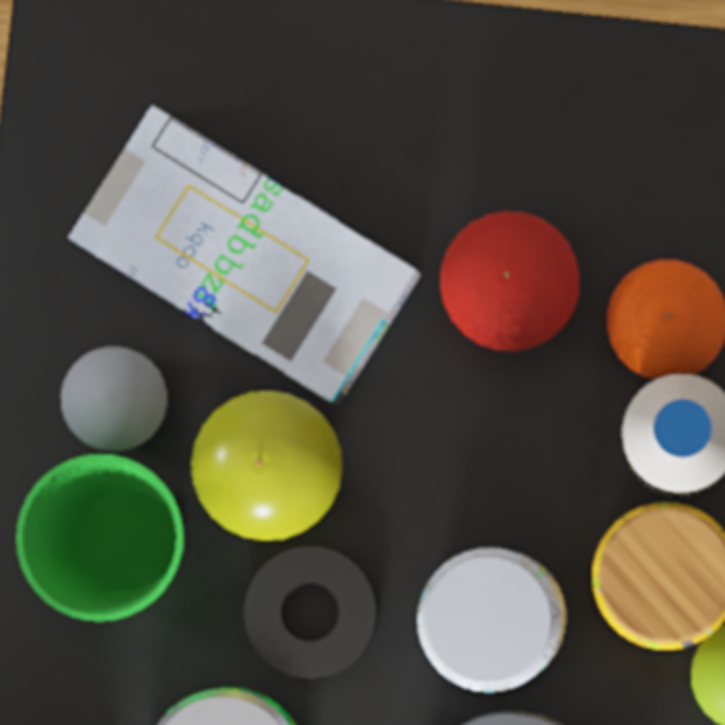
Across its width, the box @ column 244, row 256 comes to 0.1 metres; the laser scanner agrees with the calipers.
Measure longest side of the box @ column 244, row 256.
0.21 metres
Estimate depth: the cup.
2.19 metres
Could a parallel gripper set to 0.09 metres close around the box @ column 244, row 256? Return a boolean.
false
